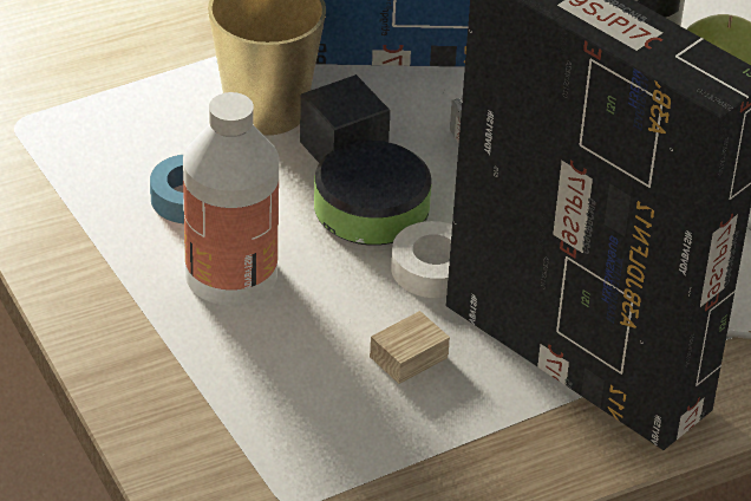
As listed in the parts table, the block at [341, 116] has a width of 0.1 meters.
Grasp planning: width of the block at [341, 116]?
0.1 meters

